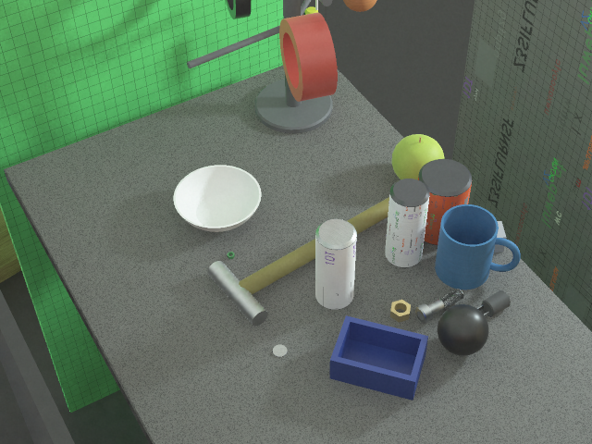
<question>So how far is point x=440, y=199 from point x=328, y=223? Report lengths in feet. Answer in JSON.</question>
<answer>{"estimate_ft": 0.6}</answer>
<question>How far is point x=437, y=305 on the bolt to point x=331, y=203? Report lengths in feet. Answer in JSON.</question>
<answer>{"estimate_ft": 0.8}</answer>
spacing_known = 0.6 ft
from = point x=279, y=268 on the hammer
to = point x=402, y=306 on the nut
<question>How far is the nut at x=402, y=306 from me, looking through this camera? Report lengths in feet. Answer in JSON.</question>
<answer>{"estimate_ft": 4.6}</answer>
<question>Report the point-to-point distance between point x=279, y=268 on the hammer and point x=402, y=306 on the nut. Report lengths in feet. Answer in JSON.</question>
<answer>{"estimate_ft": 0.6}</answer>
